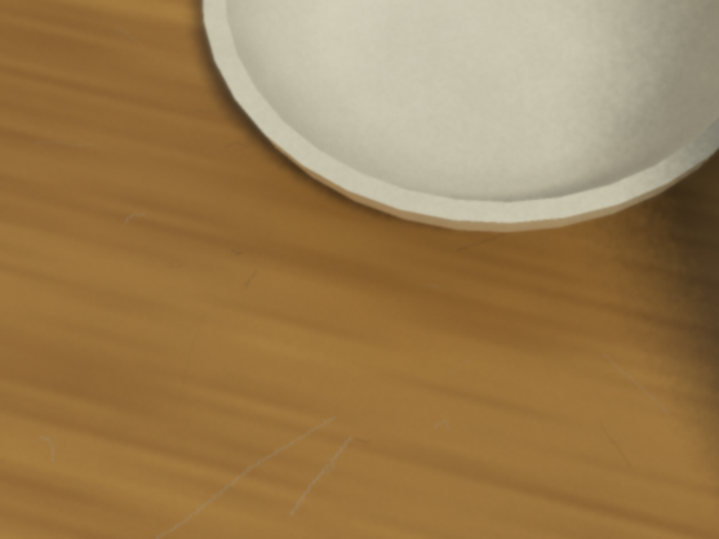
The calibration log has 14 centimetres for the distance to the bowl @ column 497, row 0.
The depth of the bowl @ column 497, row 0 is 14 centimetres.
